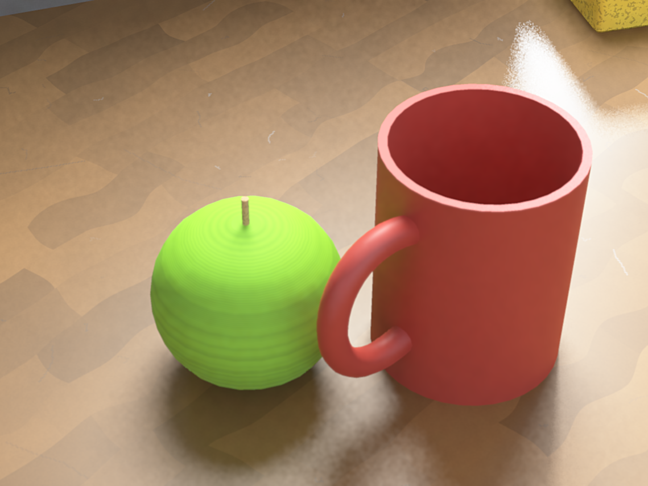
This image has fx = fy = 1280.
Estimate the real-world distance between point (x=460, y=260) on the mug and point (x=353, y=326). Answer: 8.1 cm
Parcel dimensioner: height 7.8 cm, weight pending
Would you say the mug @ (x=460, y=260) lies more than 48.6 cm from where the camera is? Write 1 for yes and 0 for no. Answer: 0
